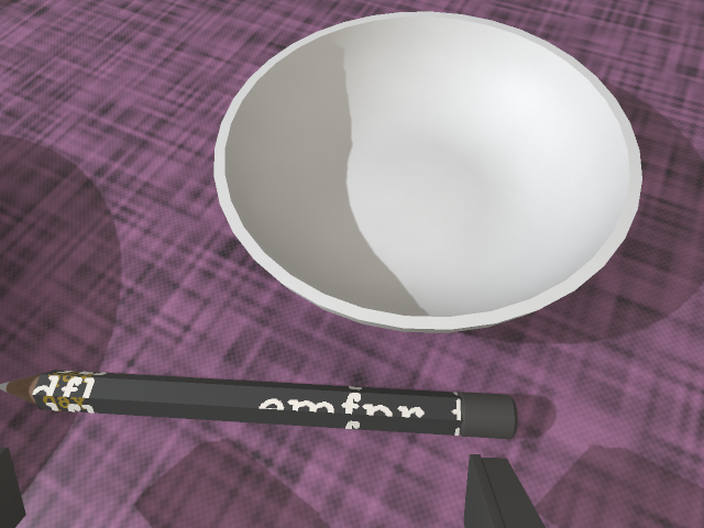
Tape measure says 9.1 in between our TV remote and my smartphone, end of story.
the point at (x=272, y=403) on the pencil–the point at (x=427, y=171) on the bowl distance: 4 in
